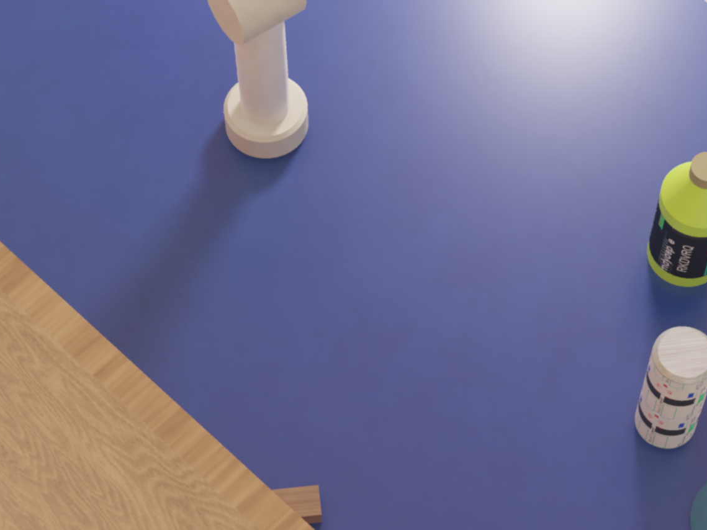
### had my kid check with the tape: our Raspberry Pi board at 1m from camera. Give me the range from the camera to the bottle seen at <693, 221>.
~1.69m

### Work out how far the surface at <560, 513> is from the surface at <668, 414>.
~0.13m

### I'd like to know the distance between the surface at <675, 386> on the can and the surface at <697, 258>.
~0.18m

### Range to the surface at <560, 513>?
~1.67m

